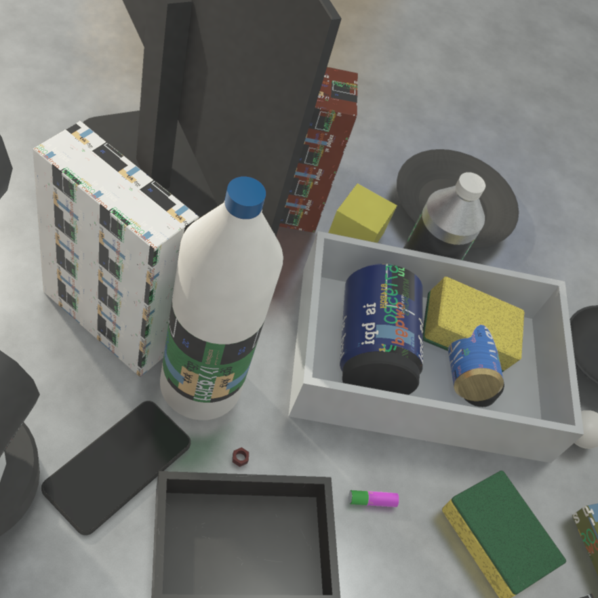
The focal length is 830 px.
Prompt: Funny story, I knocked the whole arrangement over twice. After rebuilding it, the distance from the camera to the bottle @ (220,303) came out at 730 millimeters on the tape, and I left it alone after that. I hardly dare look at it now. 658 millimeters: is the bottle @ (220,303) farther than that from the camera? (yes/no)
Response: Yes

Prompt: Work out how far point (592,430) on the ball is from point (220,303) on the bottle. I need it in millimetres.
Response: 500 millimeters

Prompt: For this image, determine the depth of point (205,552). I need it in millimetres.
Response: 833 millimeters

